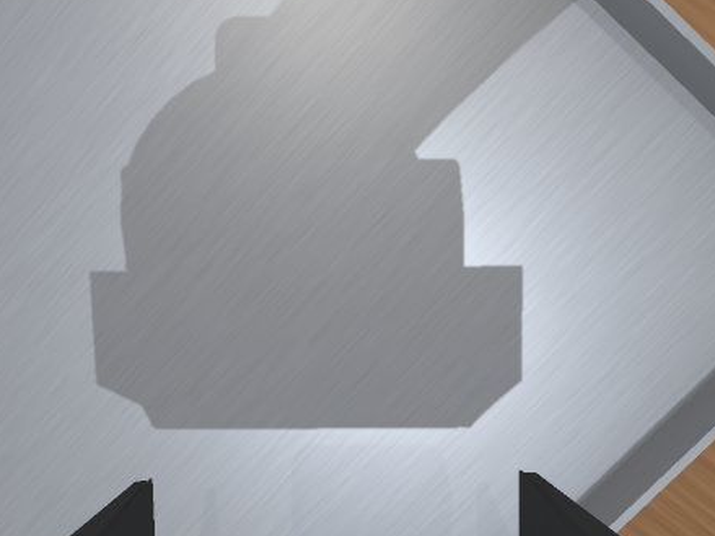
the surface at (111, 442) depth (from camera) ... 0.16 m
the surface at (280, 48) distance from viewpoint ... 0.15 m
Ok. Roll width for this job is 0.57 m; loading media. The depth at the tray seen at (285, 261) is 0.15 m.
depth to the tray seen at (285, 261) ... 0.15 m
